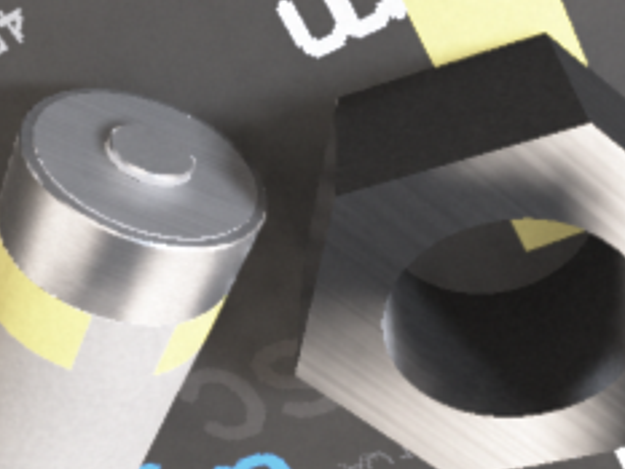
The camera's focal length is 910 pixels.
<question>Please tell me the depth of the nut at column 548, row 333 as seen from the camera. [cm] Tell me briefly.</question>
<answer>Roughly 10.5 cm.</answer>
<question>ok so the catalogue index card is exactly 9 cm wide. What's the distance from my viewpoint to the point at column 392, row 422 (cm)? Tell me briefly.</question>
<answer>I'd estimate 9.8 cm.</answer>
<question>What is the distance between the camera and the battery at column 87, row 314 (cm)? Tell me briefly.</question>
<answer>The depth is 8.4 cm.</answer>
